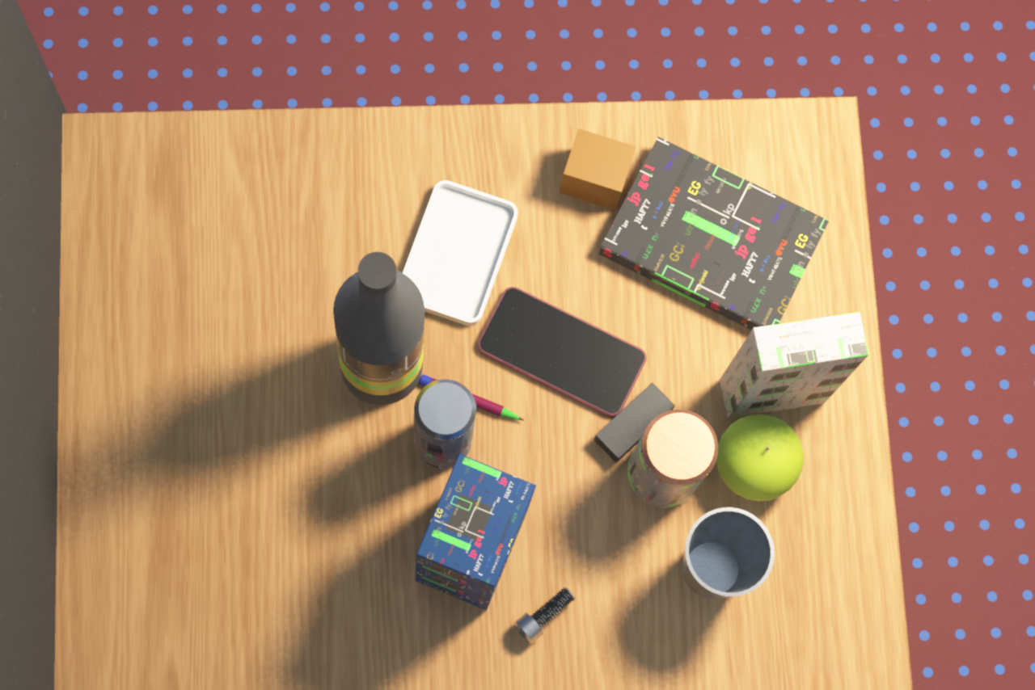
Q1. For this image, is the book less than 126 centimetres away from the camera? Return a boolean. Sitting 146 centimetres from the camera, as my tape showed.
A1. False

